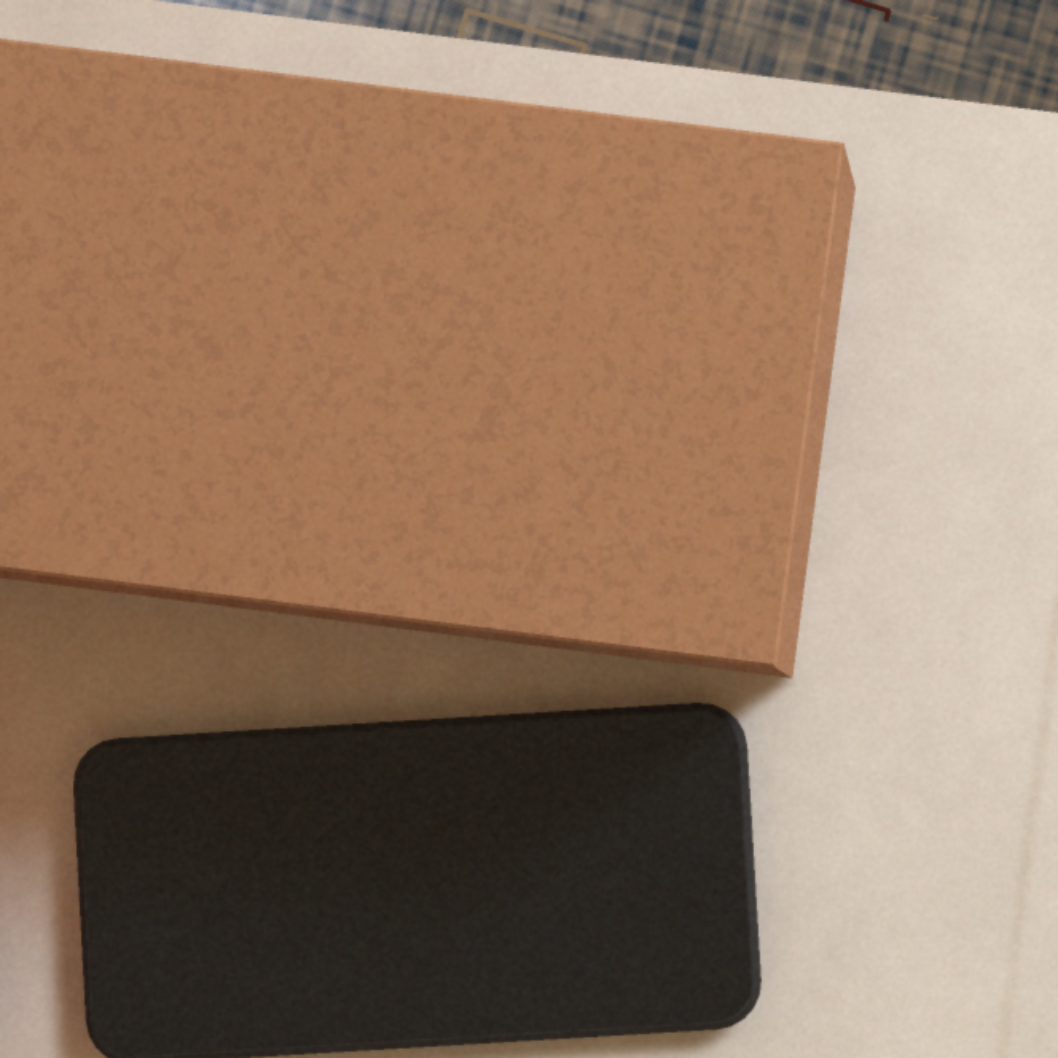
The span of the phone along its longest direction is 6in.
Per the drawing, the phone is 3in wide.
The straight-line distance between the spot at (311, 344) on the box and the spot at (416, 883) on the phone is 6in.
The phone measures 3in across.
